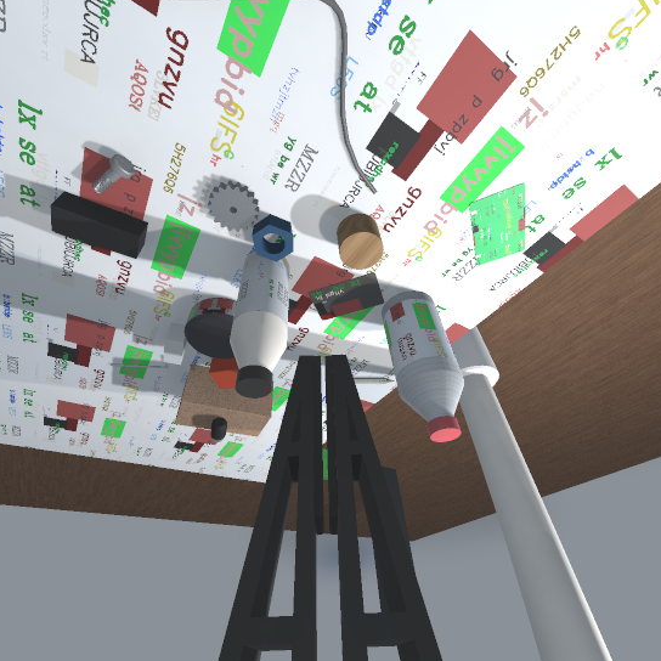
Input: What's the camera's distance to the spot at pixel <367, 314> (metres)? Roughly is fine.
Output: Depth: 0.46 meters.
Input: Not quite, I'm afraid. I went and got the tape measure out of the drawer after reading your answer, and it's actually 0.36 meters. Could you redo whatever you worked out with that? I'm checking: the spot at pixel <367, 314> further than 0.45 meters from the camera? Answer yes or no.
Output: no
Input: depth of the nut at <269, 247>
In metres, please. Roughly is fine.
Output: 0.28 meters from the camera.
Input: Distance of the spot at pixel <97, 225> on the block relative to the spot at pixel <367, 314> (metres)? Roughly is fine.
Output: I get 0.24 meters.
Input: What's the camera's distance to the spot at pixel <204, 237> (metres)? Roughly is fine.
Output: The camera is 0.28 meters from the spot at pixel <204, 237>.
